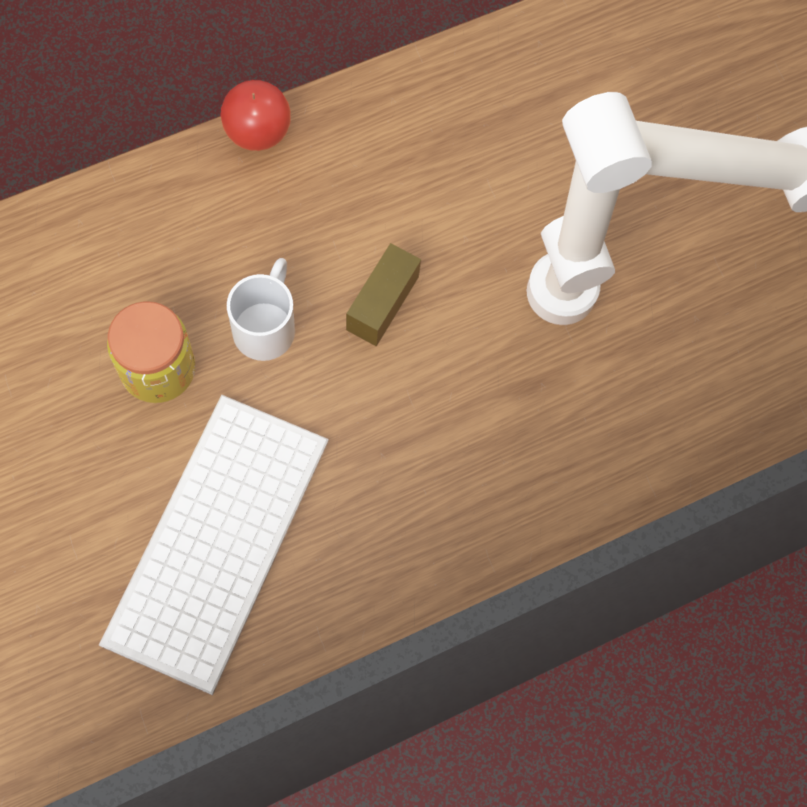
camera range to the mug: 5 ft
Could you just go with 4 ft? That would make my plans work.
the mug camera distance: 5 ft
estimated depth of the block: 5 ft
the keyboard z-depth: 5 ft
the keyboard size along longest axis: 1 ft
